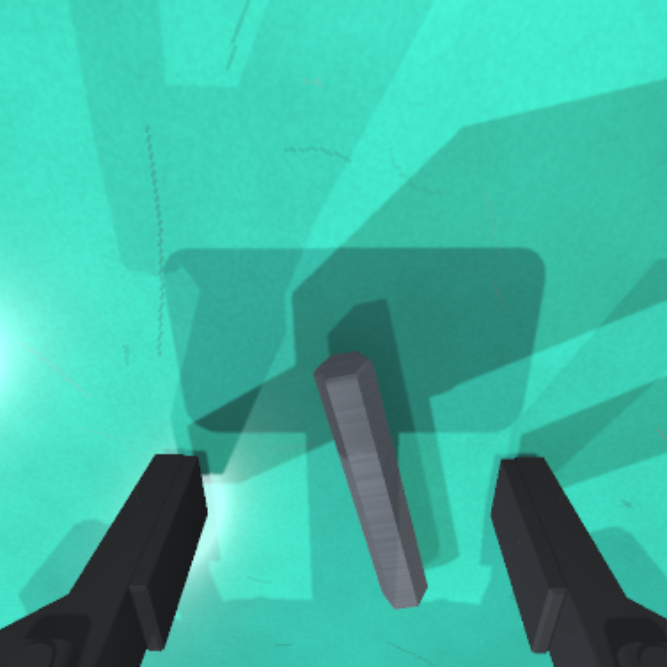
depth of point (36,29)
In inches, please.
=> 2.6 in
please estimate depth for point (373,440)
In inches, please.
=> 3.2 in
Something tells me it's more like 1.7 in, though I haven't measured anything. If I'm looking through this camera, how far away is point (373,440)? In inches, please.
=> 3.2 in
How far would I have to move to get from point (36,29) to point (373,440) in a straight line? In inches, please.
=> 2.7 in
